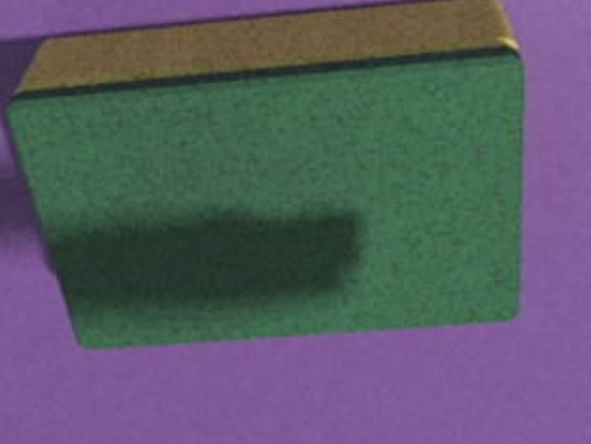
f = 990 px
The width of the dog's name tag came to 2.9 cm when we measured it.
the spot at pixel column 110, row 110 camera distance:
16.8 cm
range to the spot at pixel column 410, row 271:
18.7 cm
